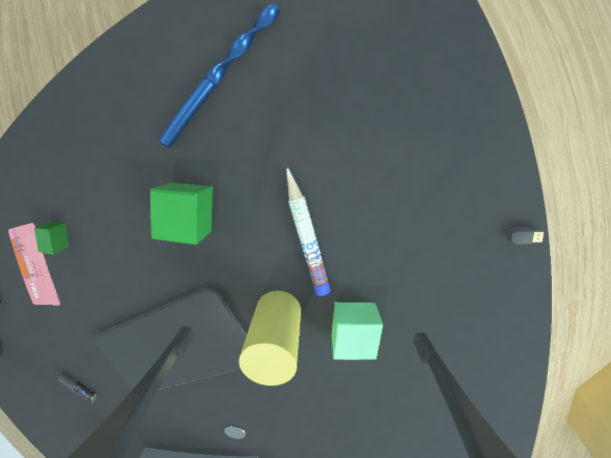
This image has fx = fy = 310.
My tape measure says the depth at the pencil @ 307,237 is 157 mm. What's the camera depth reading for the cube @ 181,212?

That's 137 mm.

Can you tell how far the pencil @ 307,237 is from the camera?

It's 157 mm.

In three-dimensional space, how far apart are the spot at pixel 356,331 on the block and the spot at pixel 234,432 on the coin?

Straight line: 155 mm.

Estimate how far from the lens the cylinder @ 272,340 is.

Depth: 128 mm.

